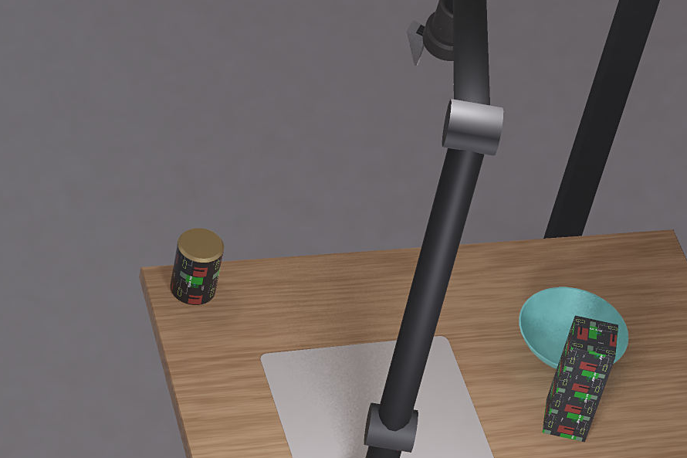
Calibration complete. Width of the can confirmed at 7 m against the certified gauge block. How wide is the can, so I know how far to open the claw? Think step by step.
7 m can't be right, so I'll go by the picture.
Depth ≈ 426.9 cm
Edges: (174, 262), (219, 271)
Size in pixels = √((219 − 174)² + (271 − 262)²) = 46 px
Focal length ≈ 2700 px
True size = depth × size in pixels ÷ focal length = 426.9 × 46 ÷ 2700 = 7.3 cm
